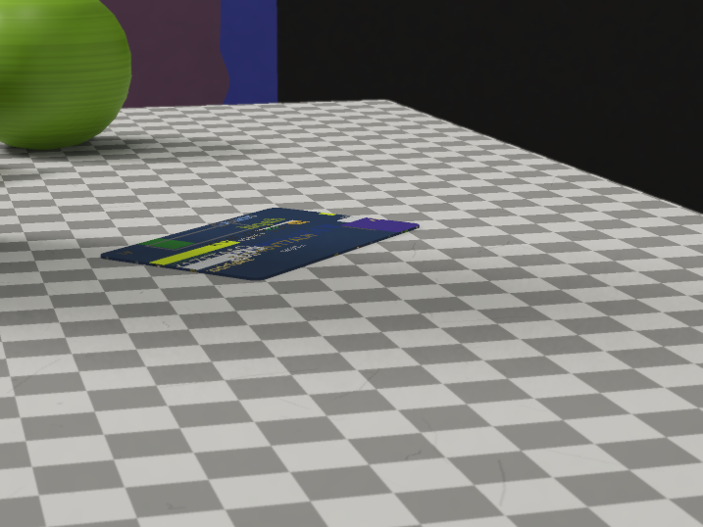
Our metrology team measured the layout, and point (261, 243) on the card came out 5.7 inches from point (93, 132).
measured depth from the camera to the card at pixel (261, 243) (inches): 12.5
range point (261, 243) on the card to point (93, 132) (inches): 5.7
